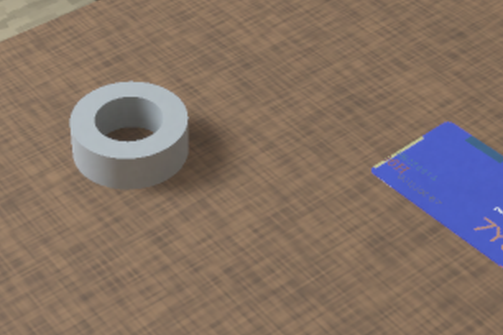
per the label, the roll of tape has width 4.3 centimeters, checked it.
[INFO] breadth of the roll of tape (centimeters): 4.3
